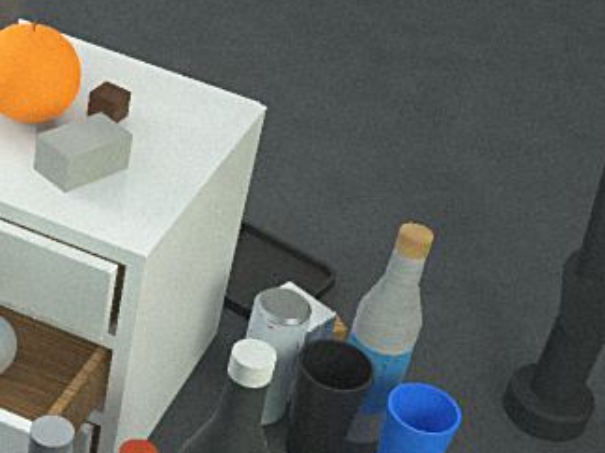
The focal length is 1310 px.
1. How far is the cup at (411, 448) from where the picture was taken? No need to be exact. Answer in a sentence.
Relative to the camera, the cup at (411, 448) sits at a depth of 1.14 meters.
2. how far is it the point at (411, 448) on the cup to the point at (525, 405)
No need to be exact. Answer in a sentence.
The Euclidean distance from the point at (411, 448) on the cup to the point at (525, 405) measures 0.21 meters.
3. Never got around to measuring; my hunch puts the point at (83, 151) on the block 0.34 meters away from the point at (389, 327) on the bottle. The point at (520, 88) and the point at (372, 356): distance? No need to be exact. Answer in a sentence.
The 3D distance between the point at (520, 88) and the point at (372, 356) comes to 0.84 meters.
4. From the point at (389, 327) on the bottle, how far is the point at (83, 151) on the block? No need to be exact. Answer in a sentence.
Going straight from the point at (389, 327) on the bottle to the point at (83, 151) on the block covers 0.33 meters.
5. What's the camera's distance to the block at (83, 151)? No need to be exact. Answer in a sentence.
The z-distance from the camera to the block at (83, 151) is 1.02 meters.
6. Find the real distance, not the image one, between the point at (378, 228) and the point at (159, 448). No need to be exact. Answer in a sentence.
Between the point at (378, 228) and the point at (159, 448), the distance is 0.48 meters.
